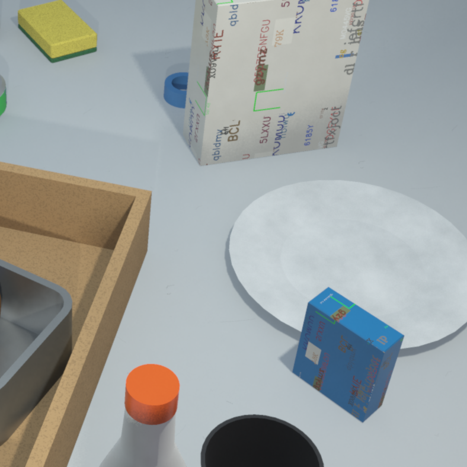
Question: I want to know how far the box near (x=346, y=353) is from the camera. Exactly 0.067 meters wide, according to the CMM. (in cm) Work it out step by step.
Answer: Actual span ≈ 6.7 cm (your figure)
Opposite edges: (302, 326), (389, 382)
Apparent span = sqrt((389 - 302)^2 + (382 - 326)^2) = 103 px
Focal length ≈ 1010 px
Distance from the camera = focal length * actual span / apparent span = 1010 * 6.7 / 103 = 65.7 cm
